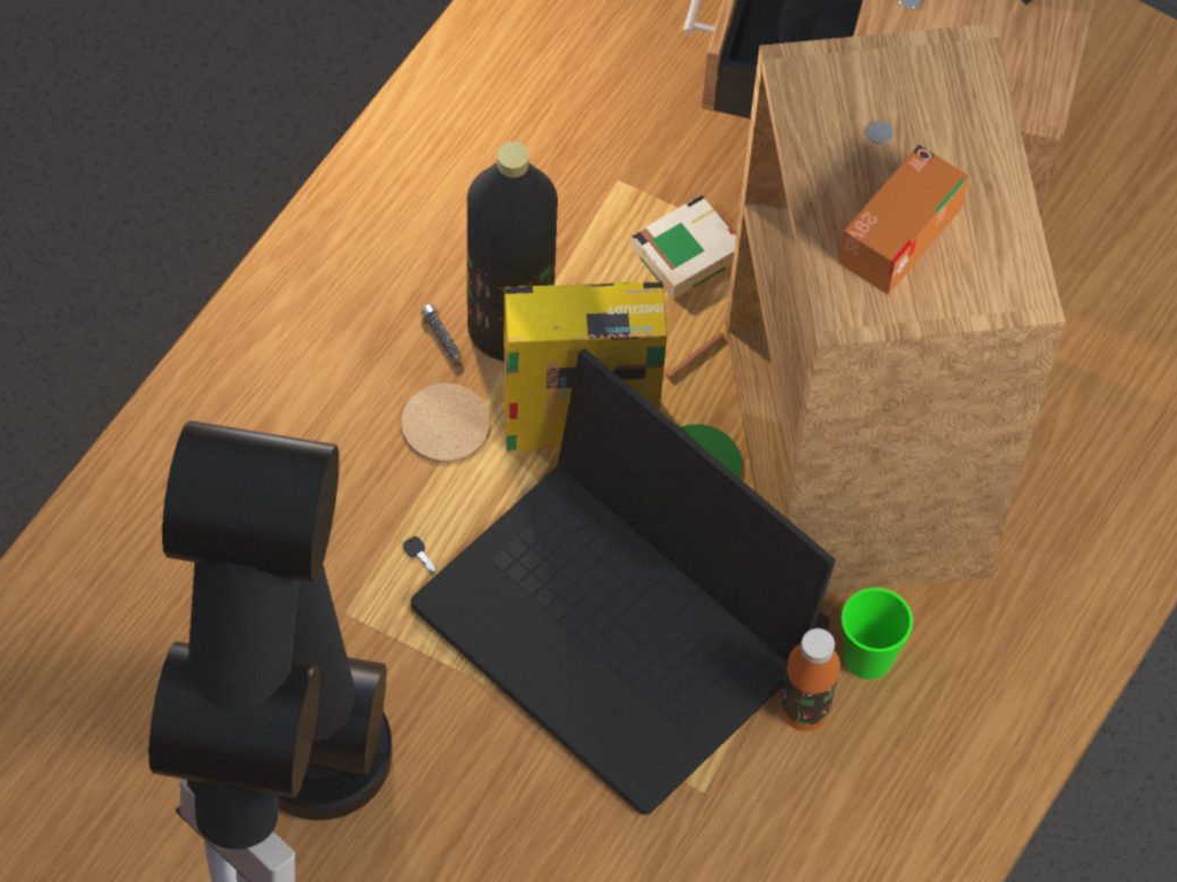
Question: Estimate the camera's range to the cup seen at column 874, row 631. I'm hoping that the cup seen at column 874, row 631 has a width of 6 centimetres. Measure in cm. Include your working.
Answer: Physical span ≈ 6.6 cm
Edges: (843, 633), (908, 633)
Span in pixels = 908 - 843 = 65 px
Focal length ≈ 3420 px
Distance from the camera = focal length × physical span / span in pixels = 3420 × 6.6 / 65 = 347.3 cm
